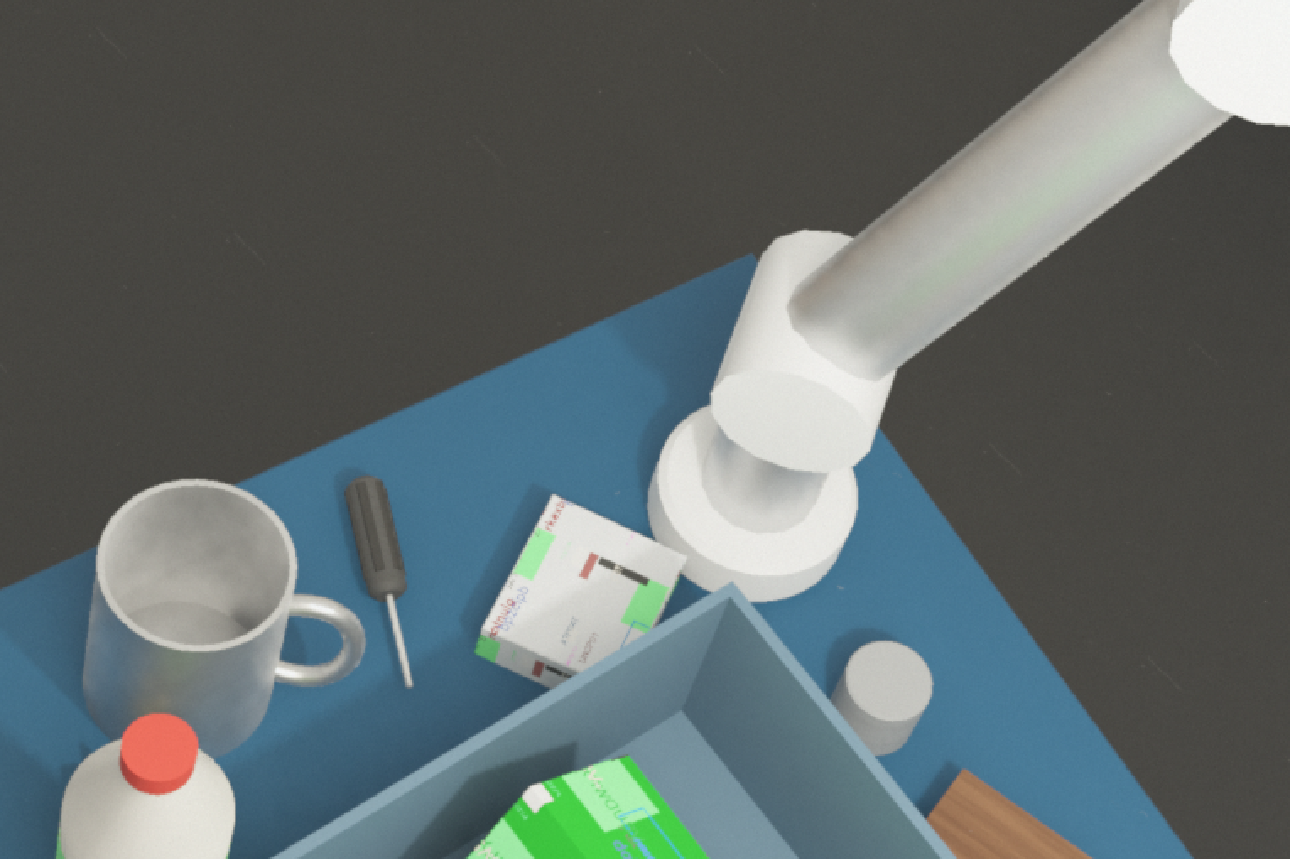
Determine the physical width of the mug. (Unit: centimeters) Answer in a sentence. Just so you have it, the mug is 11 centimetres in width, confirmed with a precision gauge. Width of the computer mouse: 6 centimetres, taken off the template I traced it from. The true width of the mug is 11 centimetres.
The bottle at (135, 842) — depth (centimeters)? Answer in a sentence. The bottle at (135, 842) has a depth from the camera of 131 centimetres.
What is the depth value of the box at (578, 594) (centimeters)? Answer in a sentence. The distance from the camera to the box at (578, 594) is 155 centimetres.
